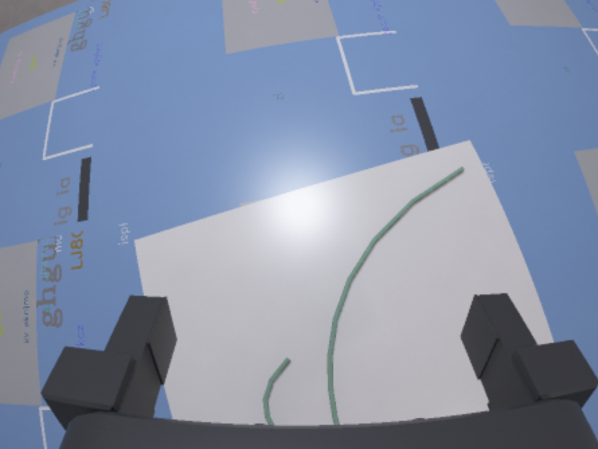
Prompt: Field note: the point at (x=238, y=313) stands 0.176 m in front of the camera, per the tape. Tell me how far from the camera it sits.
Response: The answer is 0.176 m.

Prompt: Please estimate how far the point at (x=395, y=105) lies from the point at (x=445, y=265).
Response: It comes to 0.088 m.

